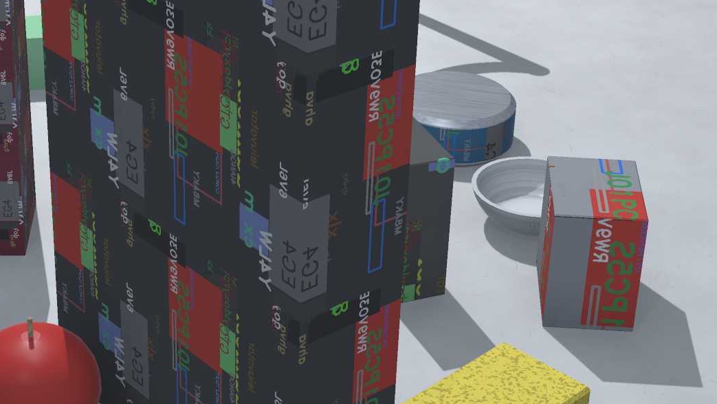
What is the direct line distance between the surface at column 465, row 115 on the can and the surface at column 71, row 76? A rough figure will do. 38 cm.
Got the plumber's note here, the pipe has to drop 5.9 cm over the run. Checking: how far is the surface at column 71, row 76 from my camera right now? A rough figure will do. 80 cm.
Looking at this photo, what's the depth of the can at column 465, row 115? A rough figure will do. 111 cm.
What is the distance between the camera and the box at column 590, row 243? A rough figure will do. 93 cm.
